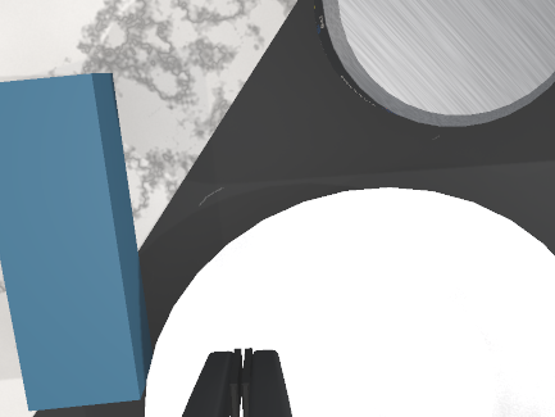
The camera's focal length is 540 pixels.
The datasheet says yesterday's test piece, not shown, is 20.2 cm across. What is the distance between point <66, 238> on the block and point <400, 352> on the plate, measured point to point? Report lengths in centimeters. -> about 13.4 cm
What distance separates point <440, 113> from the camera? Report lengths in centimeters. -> about 16.4 cm
